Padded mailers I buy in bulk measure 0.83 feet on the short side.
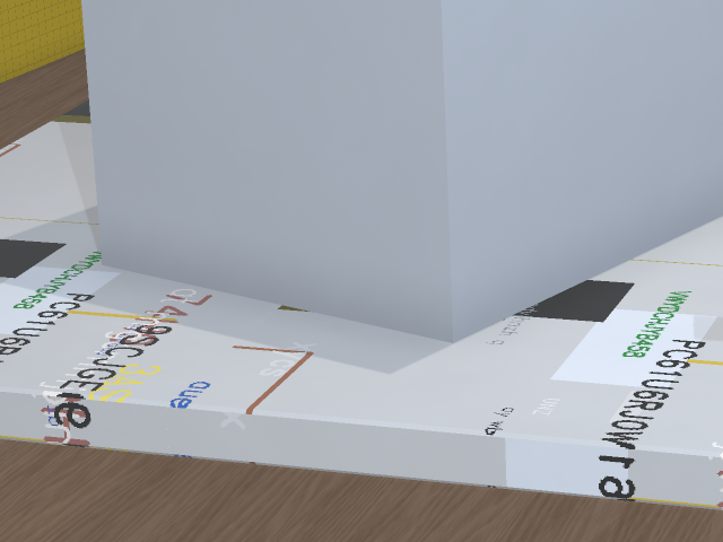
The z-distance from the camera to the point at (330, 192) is 4.7 feet.
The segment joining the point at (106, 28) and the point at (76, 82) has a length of 10.5 feet.
